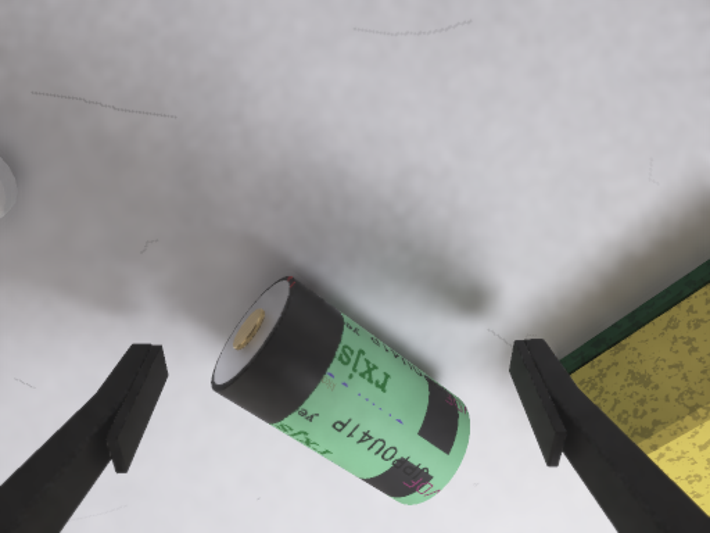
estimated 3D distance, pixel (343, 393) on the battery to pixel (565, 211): 3 inches
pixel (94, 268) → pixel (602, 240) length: 5 inches
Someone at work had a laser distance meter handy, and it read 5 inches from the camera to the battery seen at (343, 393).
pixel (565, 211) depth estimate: 5 inches
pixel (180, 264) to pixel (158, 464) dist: 3 inches
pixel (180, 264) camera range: 6 inches
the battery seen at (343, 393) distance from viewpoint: 5 inches
